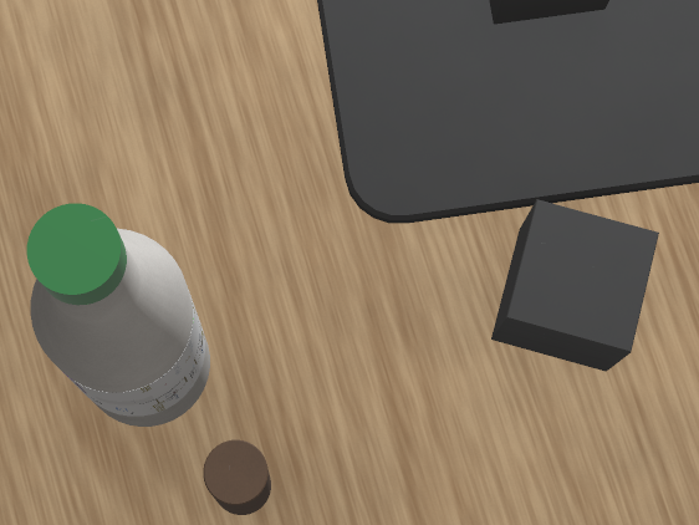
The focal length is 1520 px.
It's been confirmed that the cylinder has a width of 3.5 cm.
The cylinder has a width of 3.5 cm.
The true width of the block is 8 cm.
